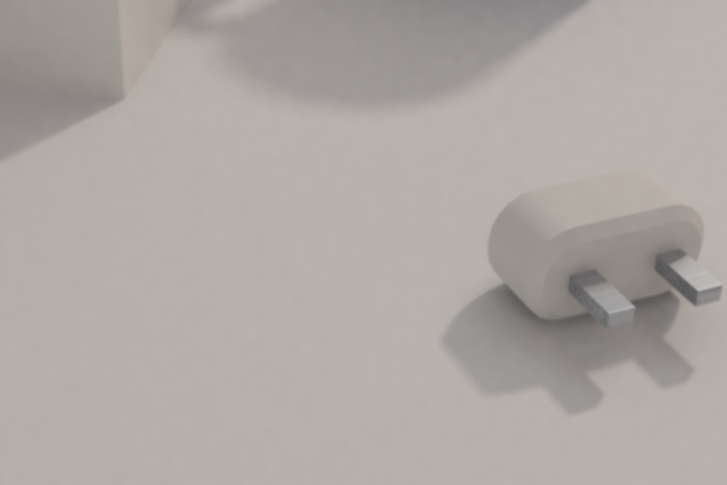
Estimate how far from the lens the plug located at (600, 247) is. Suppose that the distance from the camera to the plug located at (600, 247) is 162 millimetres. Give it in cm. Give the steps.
Distance = 16.2 cm (given)
So the depth is 16.2 cm.
